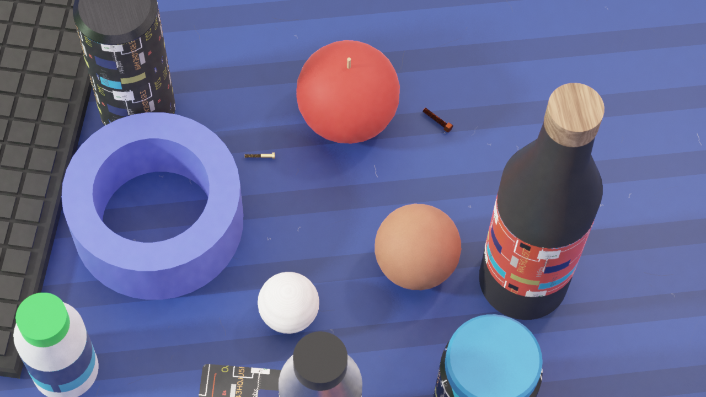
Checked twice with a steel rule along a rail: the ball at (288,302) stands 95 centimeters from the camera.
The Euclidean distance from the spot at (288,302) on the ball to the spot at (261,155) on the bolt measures 13.1 centimeters.
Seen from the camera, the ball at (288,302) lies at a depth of 95 centimeters.
